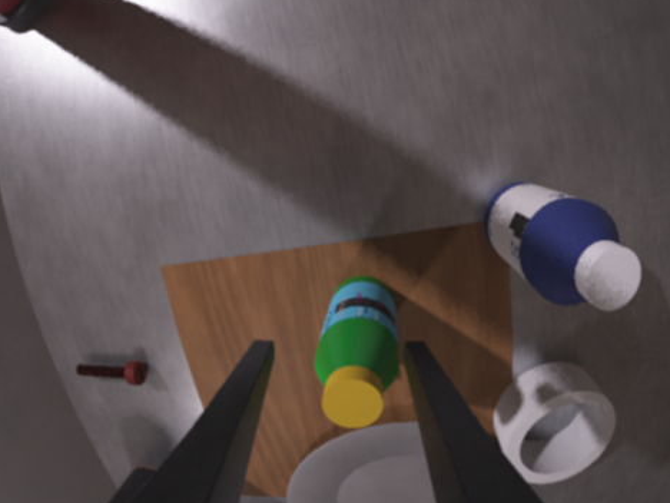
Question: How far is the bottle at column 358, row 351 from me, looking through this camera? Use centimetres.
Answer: about 22.1 centimeters

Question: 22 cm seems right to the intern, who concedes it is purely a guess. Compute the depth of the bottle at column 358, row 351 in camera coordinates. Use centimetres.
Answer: about 22.1 centimeters

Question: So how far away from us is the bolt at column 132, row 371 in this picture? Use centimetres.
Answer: about 34.8 centimeters

